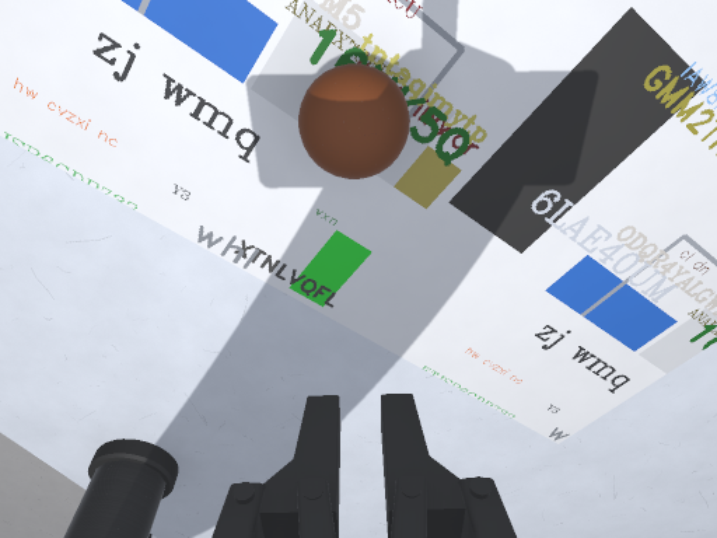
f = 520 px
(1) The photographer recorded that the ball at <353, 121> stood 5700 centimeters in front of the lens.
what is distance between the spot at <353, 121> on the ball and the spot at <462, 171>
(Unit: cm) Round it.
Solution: approximately 11 centimeters
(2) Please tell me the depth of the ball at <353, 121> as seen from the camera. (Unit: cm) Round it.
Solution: About 28 centimeters, going by the photo. Is 5700 centimeters a typo?
